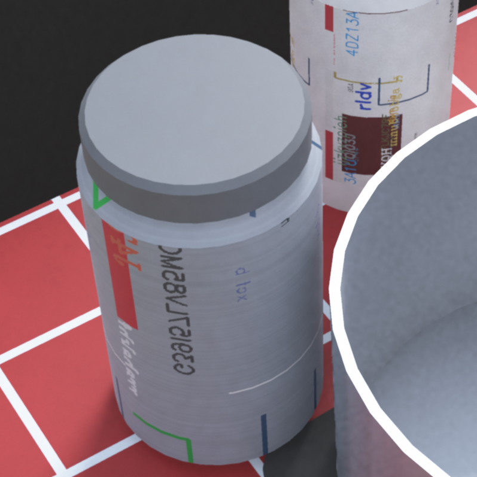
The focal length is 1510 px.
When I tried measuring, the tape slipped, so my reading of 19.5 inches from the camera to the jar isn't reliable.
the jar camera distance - 16.4 inches.
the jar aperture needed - 2.7 inches.
